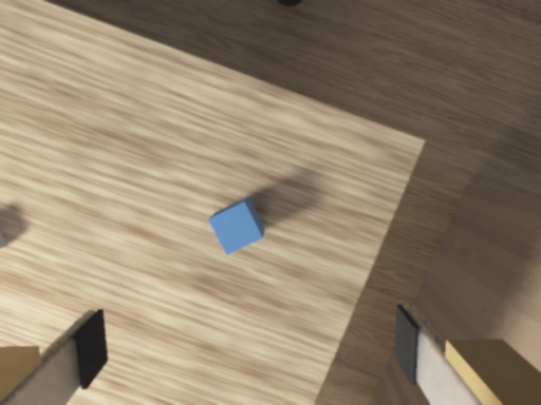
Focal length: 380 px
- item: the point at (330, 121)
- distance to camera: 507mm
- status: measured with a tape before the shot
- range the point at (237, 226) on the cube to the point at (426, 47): 1065mm
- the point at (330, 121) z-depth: 507mm
